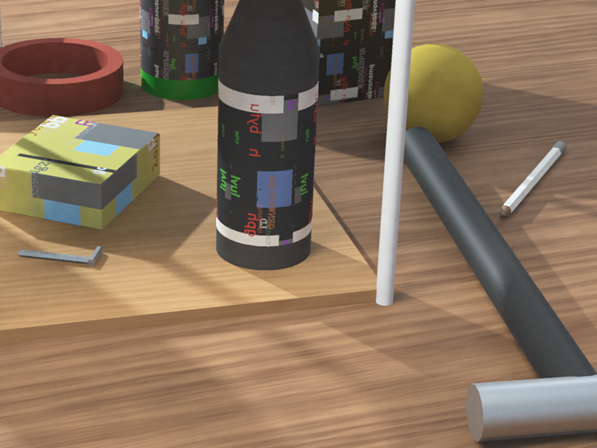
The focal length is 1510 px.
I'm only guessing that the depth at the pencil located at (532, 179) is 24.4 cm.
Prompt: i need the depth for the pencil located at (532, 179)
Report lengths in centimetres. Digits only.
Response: 96.2

